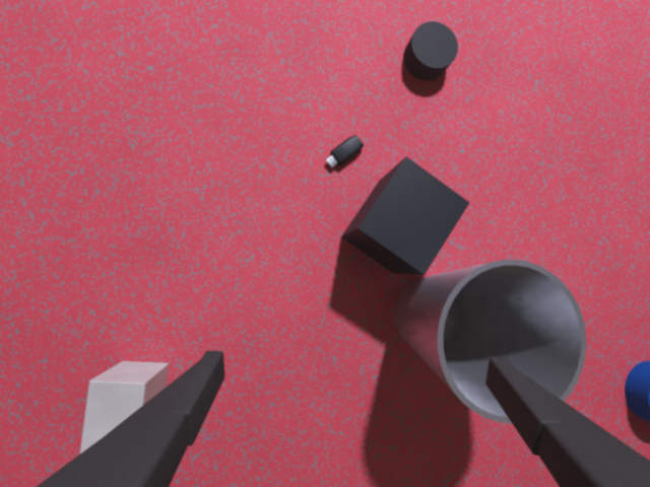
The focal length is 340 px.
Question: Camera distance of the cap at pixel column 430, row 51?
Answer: about 26.5 cm

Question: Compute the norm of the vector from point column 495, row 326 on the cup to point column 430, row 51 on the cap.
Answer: about 21.4 cm

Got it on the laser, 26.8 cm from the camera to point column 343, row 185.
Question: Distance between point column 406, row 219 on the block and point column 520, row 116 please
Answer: about 17.3 cm

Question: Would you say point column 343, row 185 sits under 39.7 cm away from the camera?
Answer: yes

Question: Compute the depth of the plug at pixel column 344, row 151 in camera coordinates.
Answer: about 26.2 cm

